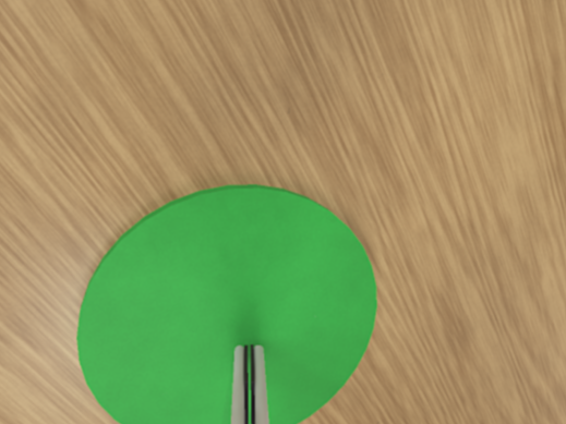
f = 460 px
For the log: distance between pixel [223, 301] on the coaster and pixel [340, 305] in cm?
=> Close to 4.3 centimetres.
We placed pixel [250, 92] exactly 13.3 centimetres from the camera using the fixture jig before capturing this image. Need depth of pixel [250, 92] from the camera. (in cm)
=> 13.3 centimetres.
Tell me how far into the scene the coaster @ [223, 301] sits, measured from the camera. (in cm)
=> The depth is 15 centimetres.
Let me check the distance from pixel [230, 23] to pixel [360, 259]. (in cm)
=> I get 8.6 centimetres.
